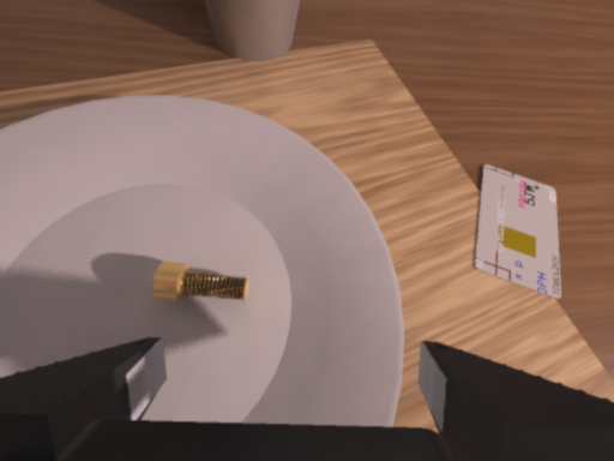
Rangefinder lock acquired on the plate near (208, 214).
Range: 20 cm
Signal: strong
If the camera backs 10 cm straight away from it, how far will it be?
It works out to 30 cm.
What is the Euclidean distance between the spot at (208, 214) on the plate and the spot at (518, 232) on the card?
Straight line: 23 cm.
